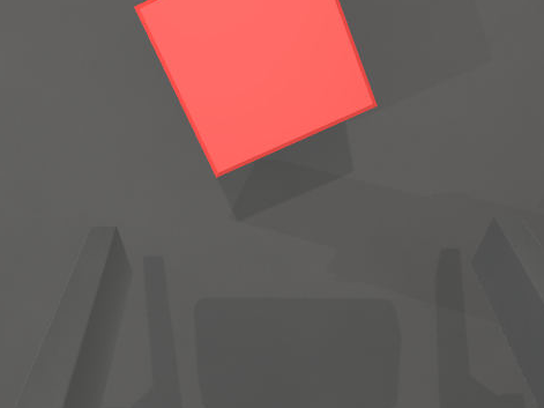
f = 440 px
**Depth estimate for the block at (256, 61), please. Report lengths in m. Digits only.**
0.082

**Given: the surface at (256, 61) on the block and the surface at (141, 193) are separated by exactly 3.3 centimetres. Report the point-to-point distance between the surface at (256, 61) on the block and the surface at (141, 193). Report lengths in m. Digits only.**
0.033

